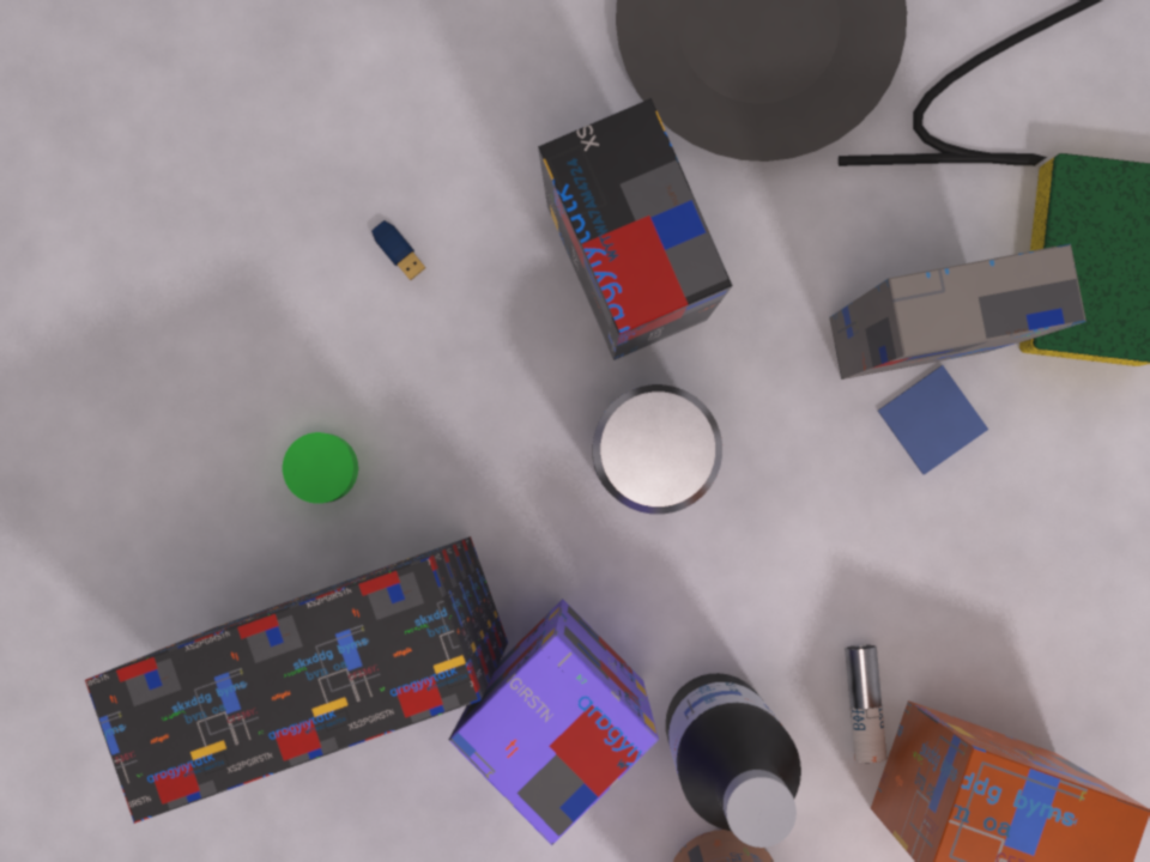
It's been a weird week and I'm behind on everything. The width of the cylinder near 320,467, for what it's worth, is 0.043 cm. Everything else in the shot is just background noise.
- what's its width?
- 0.043 cm can't be right. It looks like about 0.043 meters.
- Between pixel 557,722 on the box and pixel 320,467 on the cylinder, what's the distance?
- Approx. 0.256 meters.
